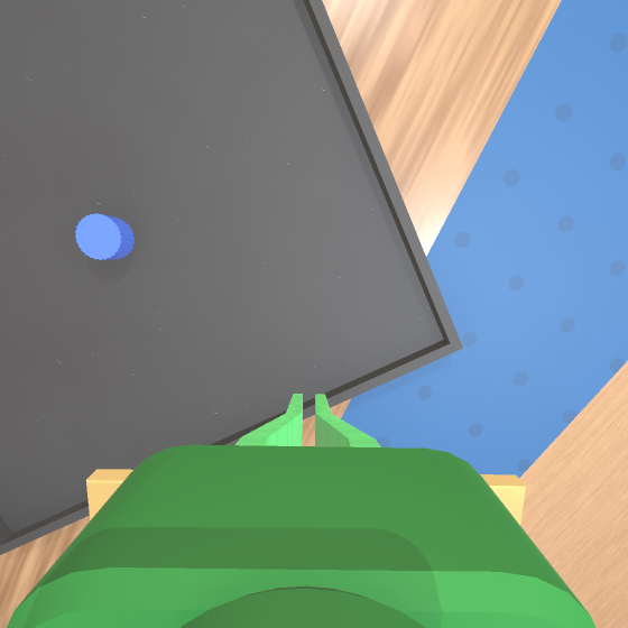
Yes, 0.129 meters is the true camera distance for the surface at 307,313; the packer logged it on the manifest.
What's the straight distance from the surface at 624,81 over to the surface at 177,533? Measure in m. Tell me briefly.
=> Straight line: 0.186 meters.
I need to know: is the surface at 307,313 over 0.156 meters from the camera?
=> no
